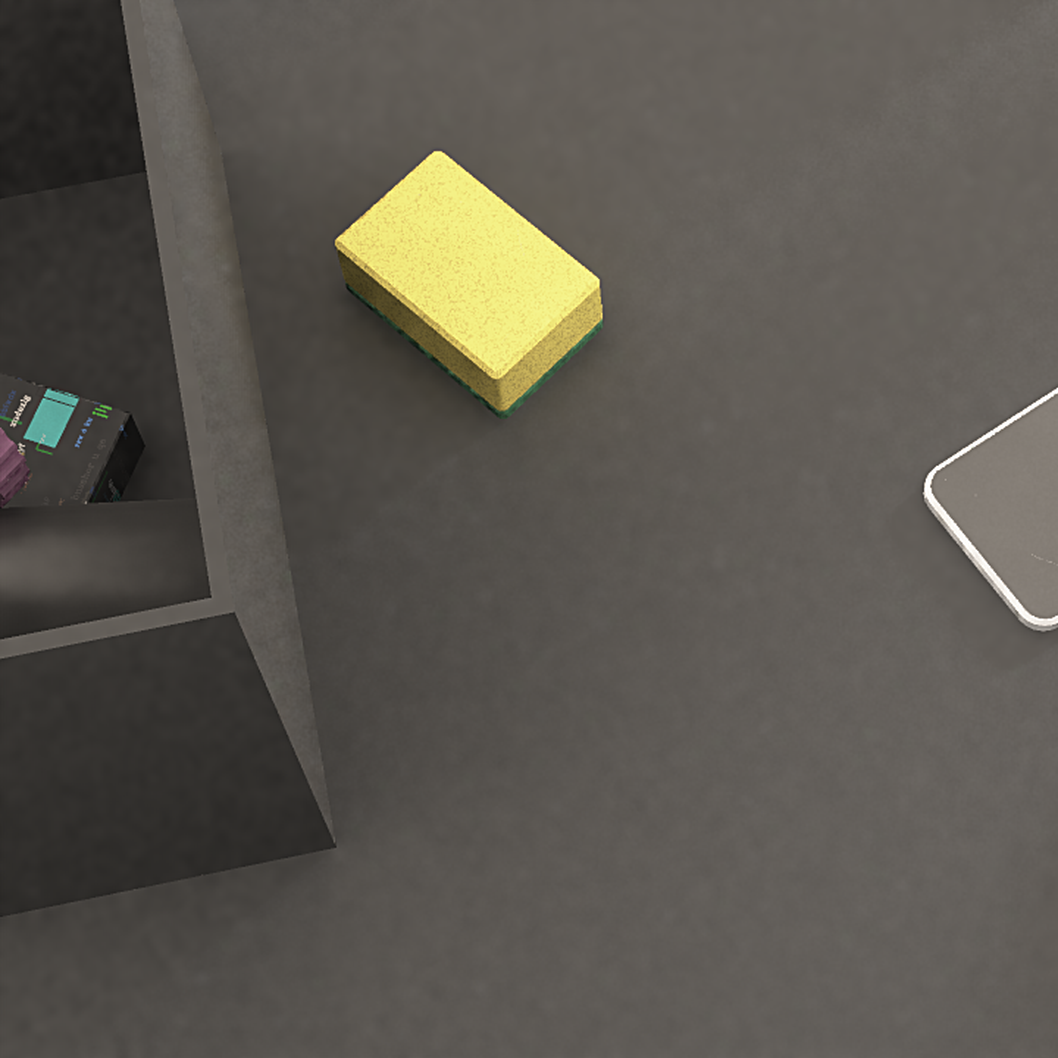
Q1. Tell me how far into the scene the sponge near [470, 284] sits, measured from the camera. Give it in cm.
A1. 103.5 centimetres

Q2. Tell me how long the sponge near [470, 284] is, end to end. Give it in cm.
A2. 9.4 centimetres

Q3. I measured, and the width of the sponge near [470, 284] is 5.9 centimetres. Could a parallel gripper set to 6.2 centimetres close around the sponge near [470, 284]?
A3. Yes

